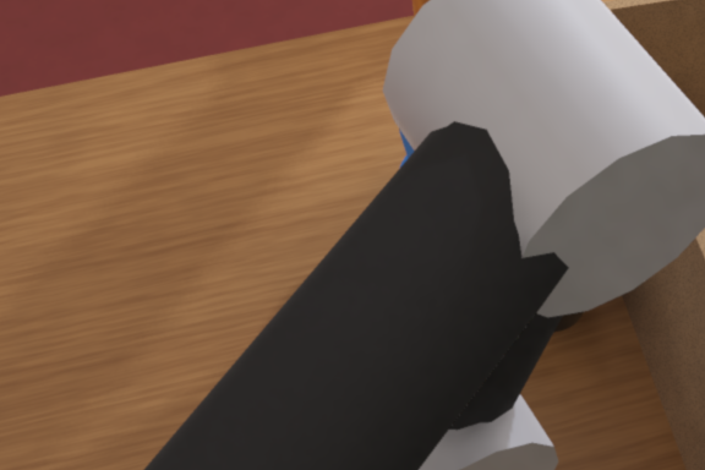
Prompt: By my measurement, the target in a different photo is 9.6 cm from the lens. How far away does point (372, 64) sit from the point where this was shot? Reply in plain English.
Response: Estimated at 101.2 cm.

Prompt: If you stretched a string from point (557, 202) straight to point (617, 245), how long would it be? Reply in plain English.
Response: Roughly 5.9 cm.

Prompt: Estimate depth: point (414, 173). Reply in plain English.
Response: 48.7 cm from the camera.

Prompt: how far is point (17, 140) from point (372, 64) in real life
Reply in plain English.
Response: 29.4 cm or so.

